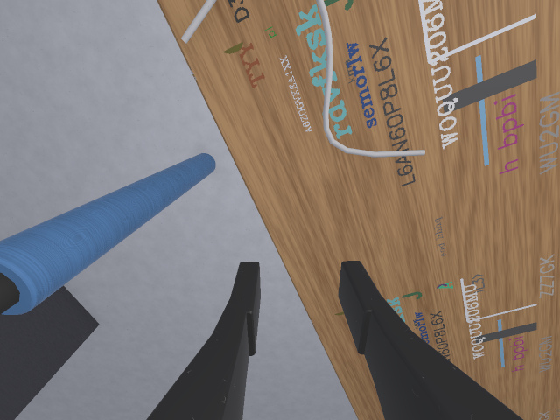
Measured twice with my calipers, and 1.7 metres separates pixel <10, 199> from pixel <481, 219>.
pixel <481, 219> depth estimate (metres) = 0.249
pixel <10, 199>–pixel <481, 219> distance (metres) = 1.7
